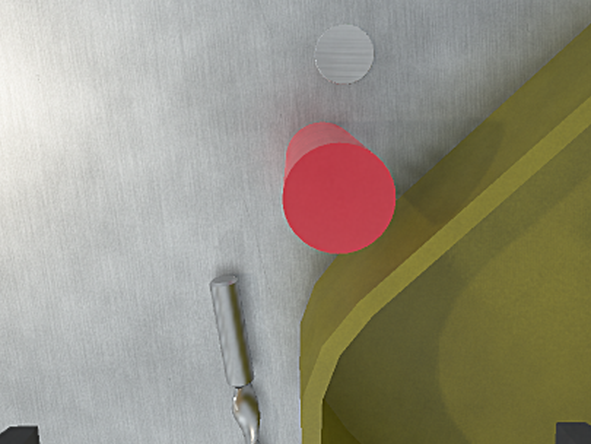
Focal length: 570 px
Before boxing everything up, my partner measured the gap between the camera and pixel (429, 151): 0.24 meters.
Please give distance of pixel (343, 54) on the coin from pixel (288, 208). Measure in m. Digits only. 0.099
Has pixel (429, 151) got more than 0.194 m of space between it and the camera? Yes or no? Yes.
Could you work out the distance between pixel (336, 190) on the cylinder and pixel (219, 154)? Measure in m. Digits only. 0.097
